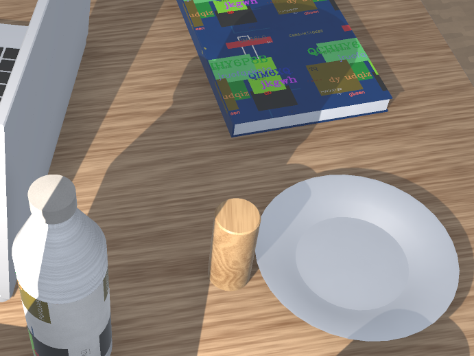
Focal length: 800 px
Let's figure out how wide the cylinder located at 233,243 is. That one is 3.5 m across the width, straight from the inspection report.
It looks closer to 3.5 cm, so I'd double-check that 3.5 m.

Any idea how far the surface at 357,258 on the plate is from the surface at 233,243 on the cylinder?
13.8 cm.

